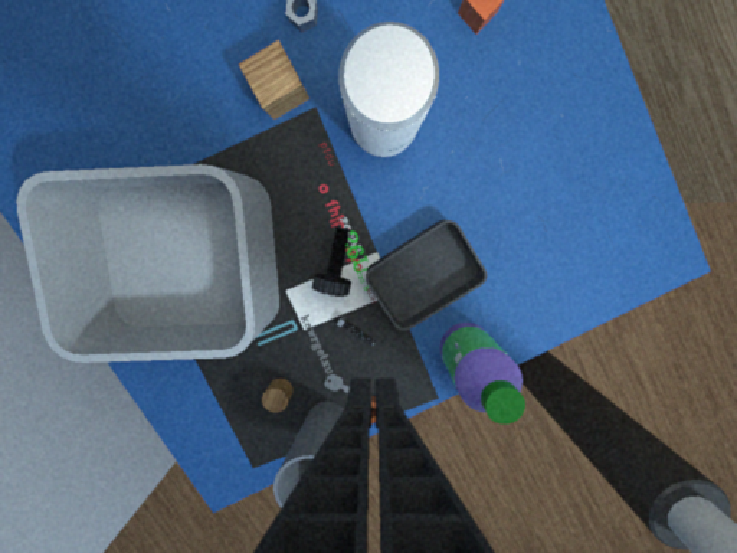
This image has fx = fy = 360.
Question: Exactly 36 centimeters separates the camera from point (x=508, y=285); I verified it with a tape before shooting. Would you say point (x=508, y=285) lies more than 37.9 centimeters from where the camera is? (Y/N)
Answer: N.

